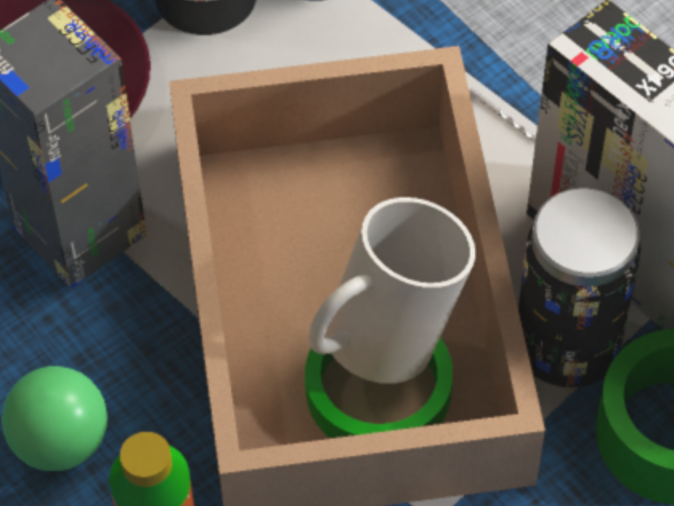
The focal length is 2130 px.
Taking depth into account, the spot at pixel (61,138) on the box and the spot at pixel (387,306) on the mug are 0.2m apart.
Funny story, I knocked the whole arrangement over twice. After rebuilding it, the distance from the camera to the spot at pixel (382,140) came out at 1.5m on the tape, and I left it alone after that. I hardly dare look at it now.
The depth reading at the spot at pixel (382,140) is 1.5m.
